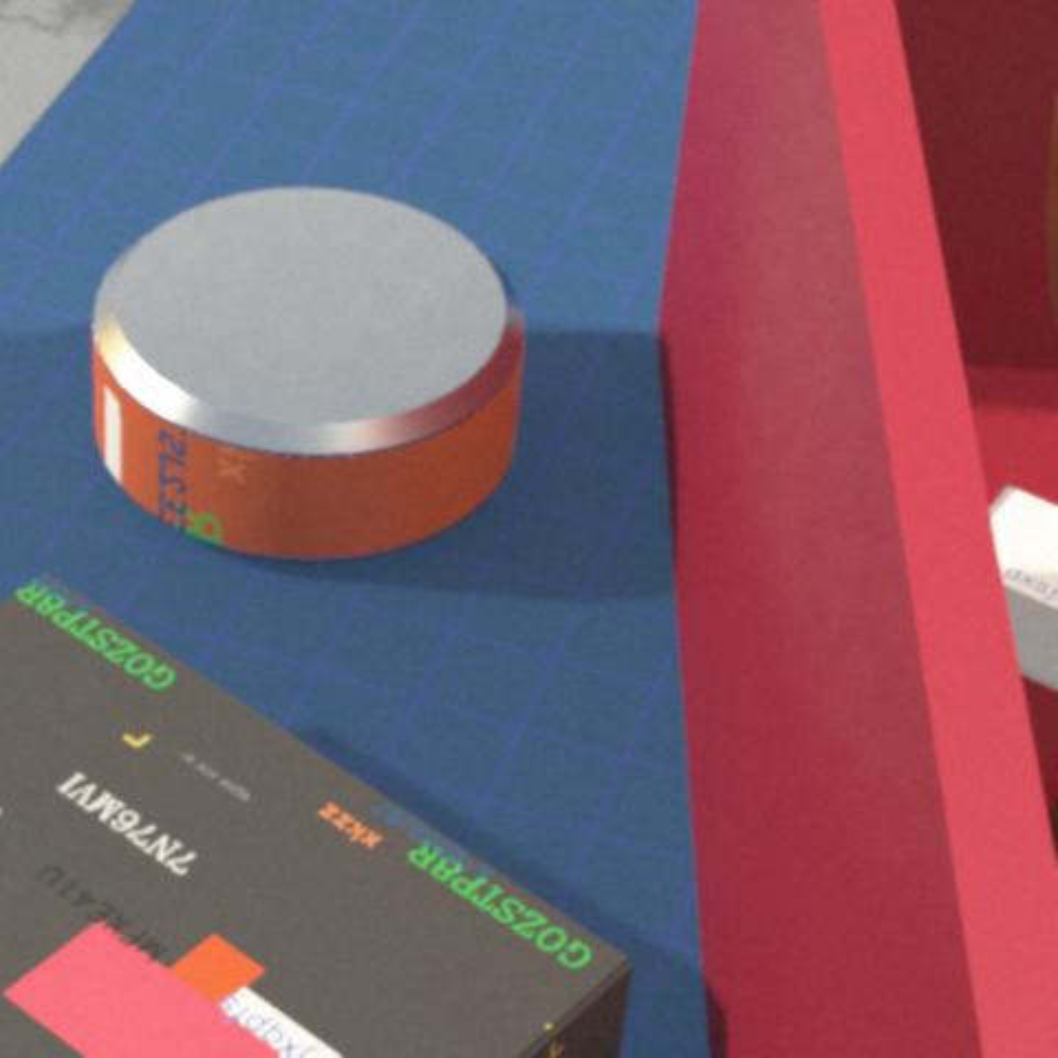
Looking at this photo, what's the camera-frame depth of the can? 61.1 cm
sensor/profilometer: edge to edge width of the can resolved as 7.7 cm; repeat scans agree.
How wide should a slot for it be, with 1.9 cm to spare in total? 9.6 cm
